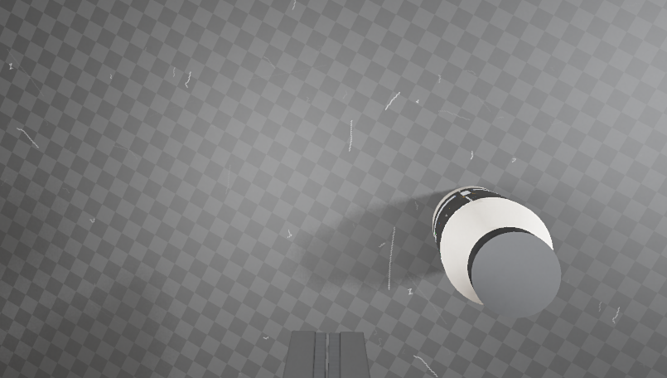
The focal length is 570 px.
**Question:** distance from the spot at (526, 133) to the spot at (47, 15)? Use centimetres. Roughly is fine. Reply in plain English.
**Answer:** The spot at (526, 133) and the spot at (47, 15) are 30 centimeters apart.

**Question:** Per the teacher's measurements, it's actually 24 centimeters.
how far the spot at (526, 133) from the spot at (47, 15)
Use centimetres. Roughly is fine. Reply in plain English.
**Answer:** The spot at (526, 133) and the spot at (47, 15) are 24 centimeters apart.

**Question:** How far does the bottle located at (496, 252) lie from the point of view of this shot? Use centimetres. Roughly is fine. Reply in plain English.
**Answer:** The camera is separated from the bottle located at (496, 252) by 16 centimeters.

